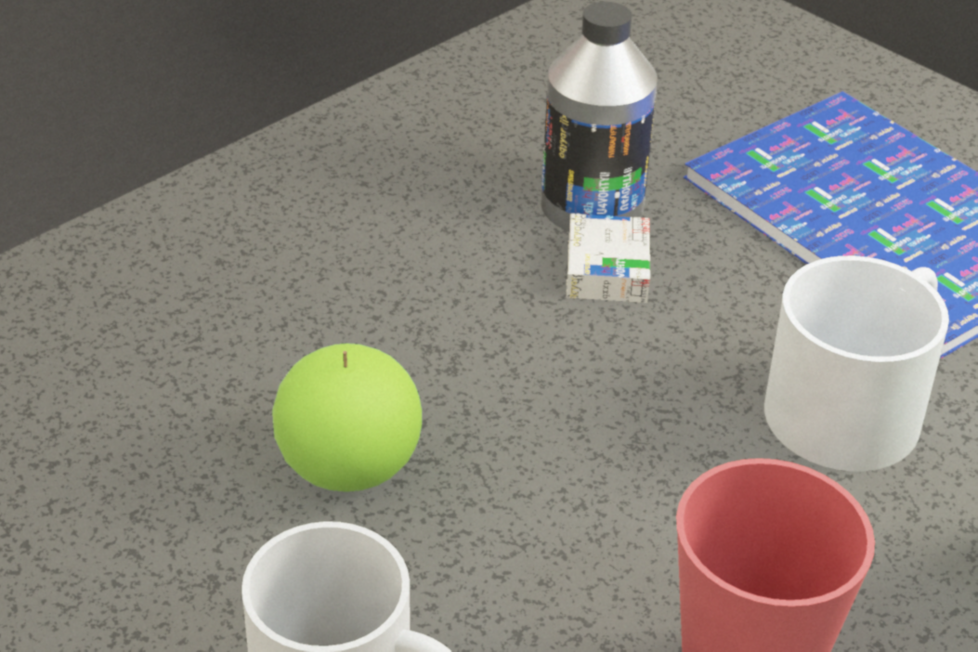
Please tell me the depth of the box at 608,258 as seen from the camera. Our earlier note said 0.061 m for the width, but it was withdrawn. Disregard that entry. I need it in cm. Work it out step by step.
Real span ≈ 4.9 cm
Endpoints: (569, 255), (648, 260)
Span in pixels = √((648 - 569)² + (260 - 255)²) = 79 px
Focal length ≈ 1680 px
Depth = focal length × real span / span in pixels = 1680 × 4.9 / 79 = 104.2 cm
